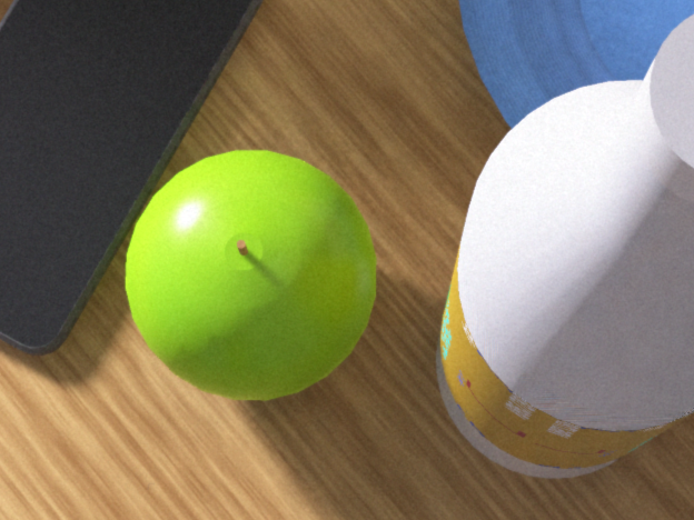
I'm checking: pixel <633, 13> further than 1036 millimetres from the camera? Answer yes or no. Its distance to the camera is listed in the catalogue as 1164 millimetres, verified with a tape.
yes
